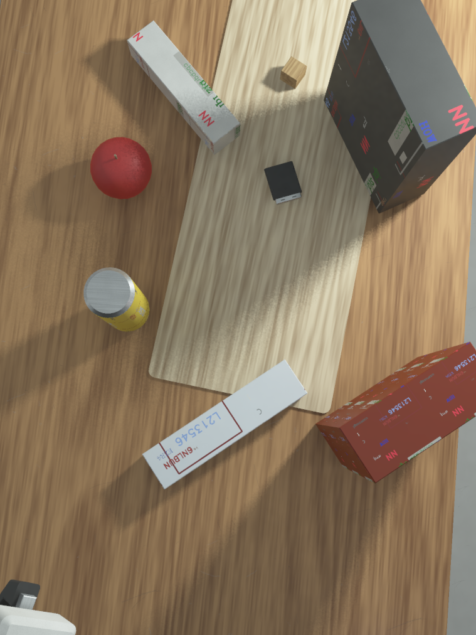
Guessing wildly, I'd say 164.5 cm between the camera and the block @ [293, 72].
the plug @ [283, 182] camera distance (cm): 86.4
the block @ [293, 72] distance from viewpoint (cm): 86.7
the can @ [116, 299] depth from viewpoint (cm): 72
